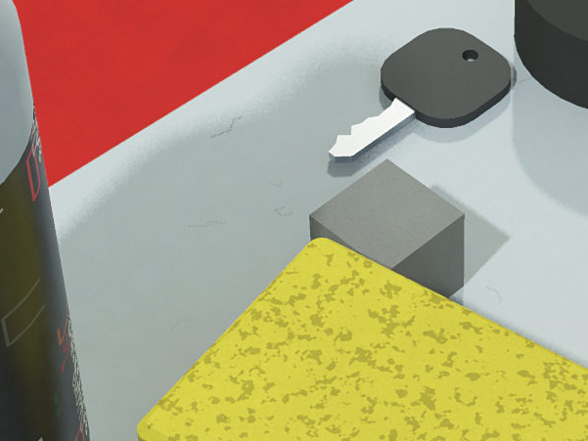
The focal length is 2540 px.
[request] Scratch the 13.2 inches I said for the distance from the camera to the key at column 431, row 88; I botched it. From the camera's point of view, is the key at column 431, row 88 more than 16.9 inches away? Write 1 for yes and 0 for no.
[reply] 1
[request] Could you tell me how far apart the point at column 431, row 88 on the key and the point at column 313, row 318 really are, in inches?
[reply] 4.5
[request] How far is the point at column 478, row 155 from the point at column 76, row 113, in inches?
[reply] 41.4
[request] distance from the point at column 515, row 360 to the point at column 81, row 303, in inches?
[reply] 4.5
